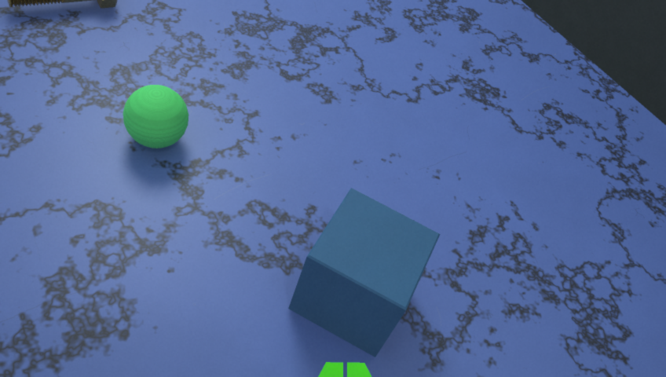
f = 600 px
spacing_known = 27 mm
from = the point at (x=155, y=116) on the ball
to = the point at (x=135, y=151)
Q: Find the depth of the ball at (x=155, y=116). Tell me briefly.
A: The ball at (x=155, y=116) is at a depth of 270 mm.
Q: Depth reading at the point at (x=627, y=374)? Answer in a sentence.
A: The range from the camera to the point at (x=627, y=374) is 271 mm.
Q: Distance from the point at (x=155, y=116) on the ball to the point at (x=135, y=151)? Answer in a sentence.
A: The point at (x=155, y=116) on the ball and the point at (x=135, y=151) are 27 mm apart.
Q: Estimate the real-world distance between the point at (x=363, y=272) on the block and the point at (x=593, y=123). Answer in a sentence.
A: Going straight from the point at (x=363, y=272) on the block to the point at (x=593, y=123) covers 239 mm.
